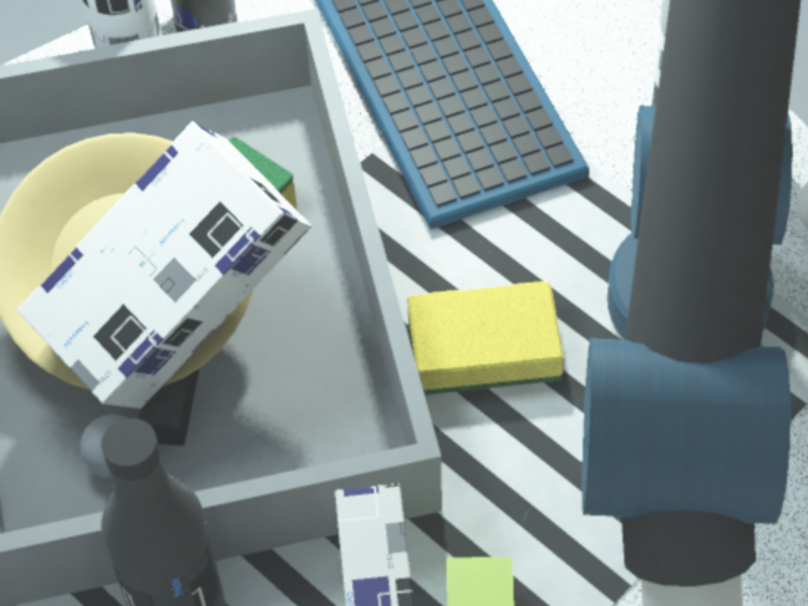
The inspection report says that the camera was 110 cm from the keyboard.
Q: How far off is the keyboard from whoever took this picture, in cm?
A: 110
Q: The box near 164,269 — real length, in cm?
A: 13.3
